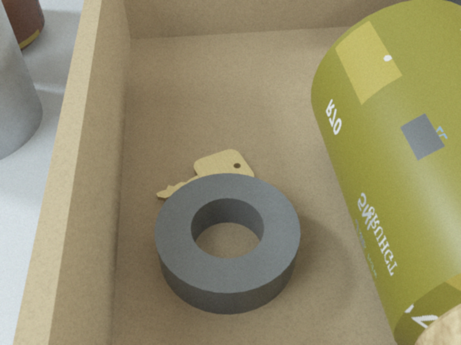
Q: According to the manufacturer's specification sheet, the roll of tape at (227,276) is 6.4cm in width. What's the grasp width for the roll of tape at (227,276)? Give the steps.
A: Real span = 6.4 cm (as stated)
Answer: 6.4 cm
